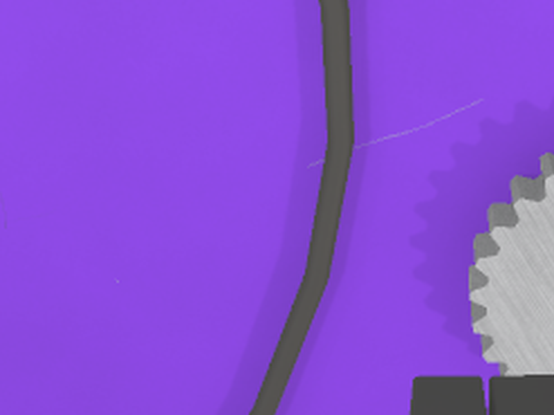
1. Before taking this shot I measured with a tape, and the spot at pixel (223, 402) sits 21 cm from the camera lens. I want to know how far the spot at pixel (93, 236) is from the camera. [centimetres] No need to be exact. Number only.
20
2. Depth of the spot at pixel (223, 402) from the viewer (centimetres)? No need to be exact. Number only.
21
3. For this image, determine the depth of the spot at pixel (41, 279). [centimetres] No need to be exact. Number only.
20
